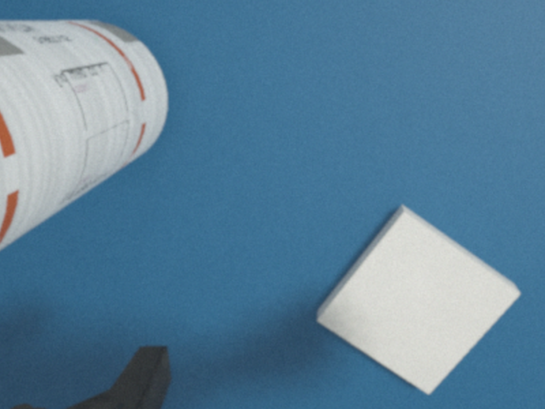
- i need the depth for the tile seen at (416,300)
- 23.1 cm
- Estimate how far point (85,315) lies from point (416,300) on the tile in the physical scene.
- 13.9 cm
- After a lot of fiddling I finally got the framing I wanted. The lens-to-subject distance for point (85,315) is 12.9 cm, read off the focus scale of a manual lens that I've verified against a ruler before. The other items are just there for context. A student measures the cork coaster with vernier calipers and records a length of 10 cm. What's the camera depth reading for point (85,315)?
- 12.9 cm
